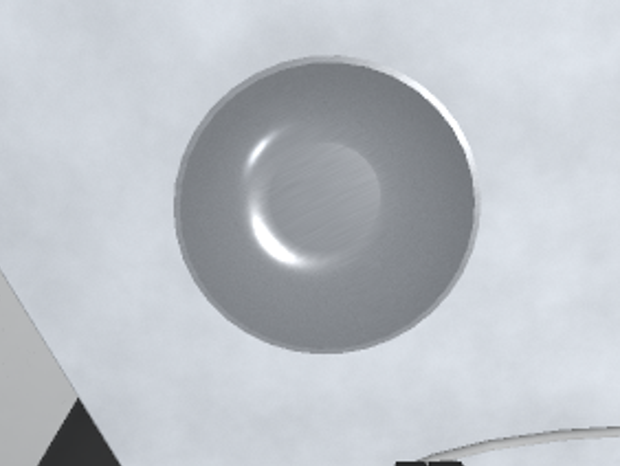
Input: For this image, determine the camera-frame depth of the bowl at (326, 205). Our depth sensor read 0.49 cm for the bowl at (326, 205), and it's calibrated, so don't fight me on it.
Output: Roughly 34.9 cm. The 0.49 cm figure must have the wrong number or unit.
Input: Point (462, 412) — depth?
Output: Roughly 39.2 cm.
